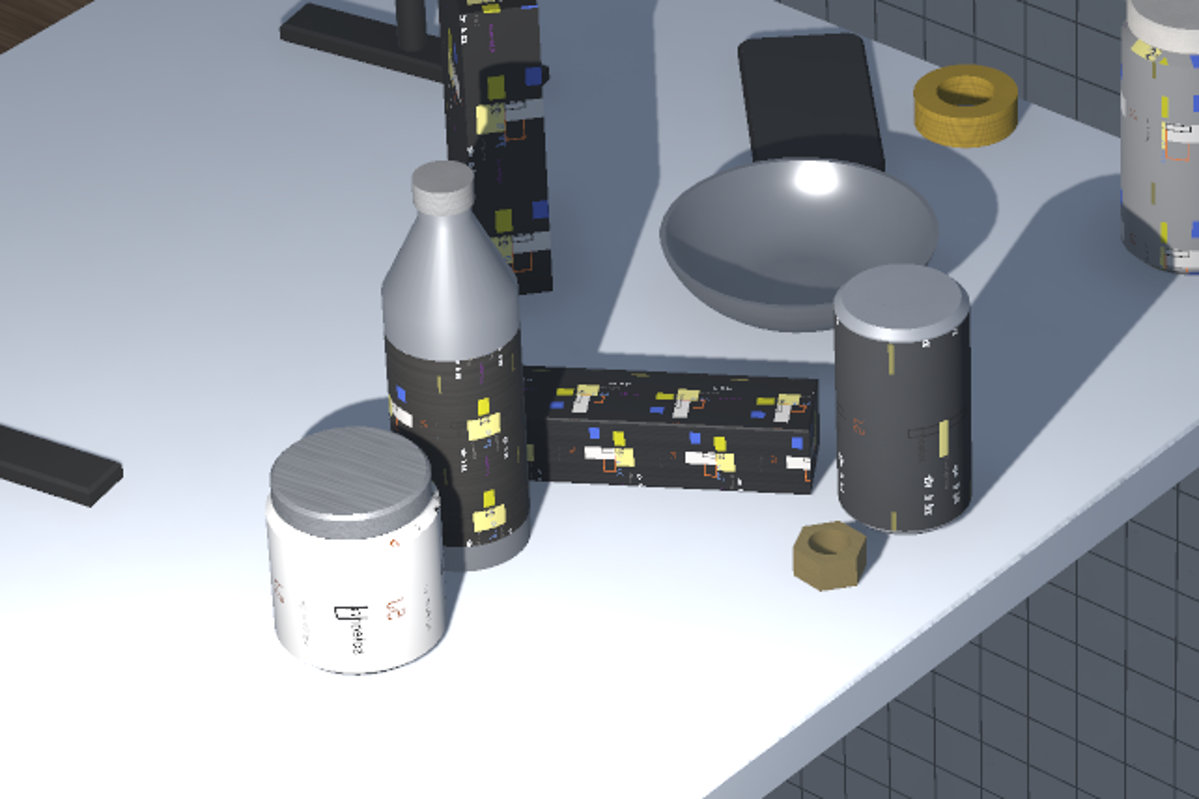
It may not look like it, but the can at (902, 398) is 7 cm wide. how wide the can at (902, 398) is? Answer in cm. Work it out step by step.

Real size: about 7.0 cm (given)
Answer: 7.0 cm
